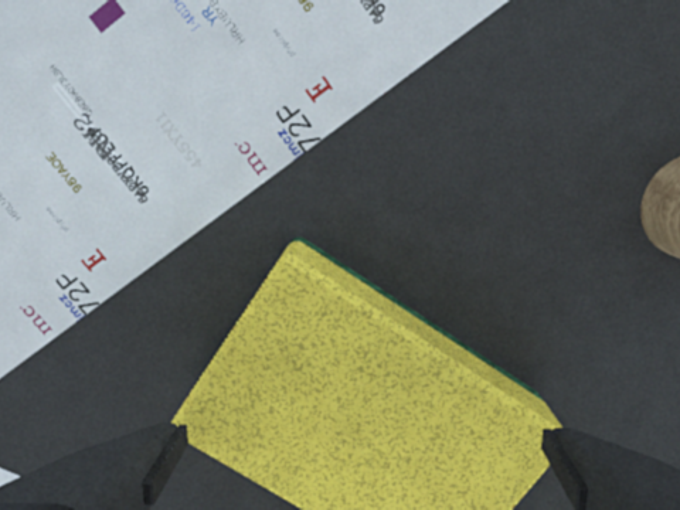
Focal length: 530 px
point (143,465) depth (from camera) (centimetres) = 12.1
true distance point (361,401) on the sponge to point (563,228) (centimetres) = 8.2
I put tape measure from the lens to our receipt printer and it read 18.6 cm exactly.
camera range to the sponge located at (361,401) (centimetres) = 14.6
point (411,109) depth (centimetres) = 15.6
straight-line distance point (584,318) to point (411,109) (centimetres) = 8.7
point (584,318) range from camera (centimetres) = 16.8
